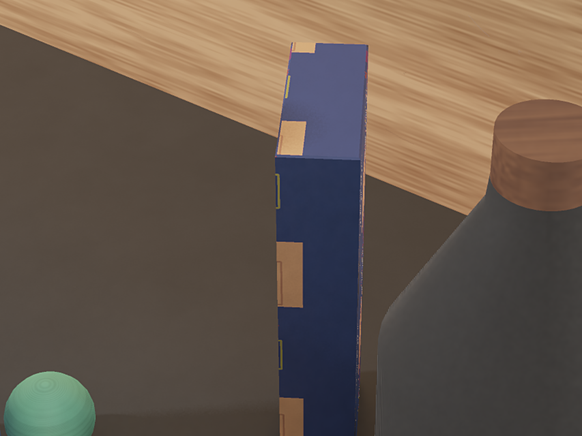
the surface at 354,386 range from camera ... 67.6 centimeters
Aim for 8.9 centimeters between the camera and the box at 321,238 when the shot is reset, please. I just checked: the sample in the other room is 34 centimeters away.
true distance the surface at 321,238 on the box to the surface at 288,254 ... 1.6 centimeters
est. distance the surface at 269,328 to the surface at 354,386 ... 15.2 centimeters
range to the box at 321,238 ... 62.7 centimeters
